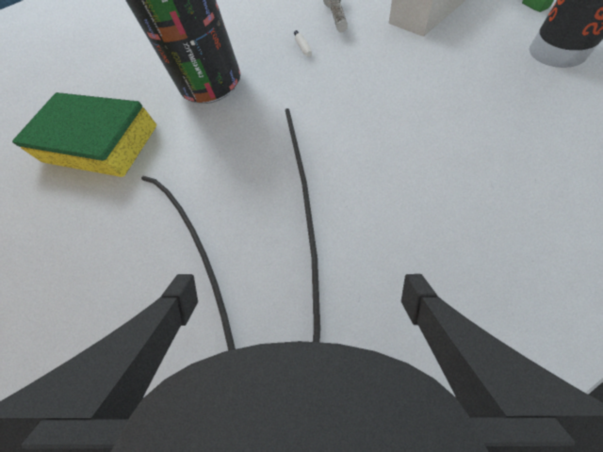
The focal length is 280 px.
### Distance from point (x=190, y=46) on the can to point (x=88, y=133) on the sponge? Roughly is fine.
around 4in

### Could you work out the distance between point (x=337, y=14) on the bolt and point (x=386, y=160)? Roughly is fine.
around 7in

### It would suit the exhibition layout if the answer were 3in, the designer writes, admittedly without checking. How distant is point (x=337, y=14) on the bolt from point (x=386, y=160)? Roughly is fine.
around 7in

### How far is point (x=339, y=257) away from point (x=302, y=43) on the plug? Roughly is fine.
around 9in

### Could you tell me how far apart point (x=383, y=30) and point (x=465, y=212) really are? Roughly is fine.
around 9in

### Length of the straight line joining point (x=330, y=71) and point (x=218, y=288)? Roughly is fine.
around 9in

